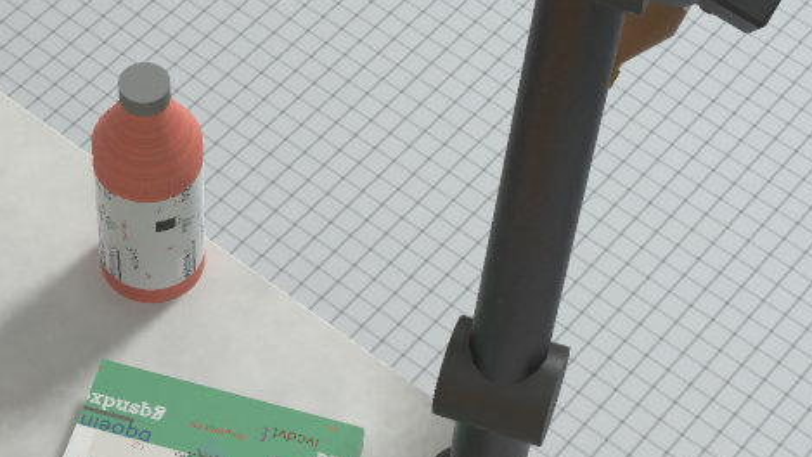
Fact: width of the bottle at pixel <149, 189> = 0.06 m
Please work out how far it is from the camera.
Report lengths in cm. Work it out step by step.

True span ≈ 6.0 cm (from the question)
Edges: (94, 182), (203, 182)
Span in the image = 203 - 94 = 109 px
Focal length ≈ 2380 px
Distance = focal length * true span / span in the image = 2380 * 6.0 / 109 = 131.0 cm
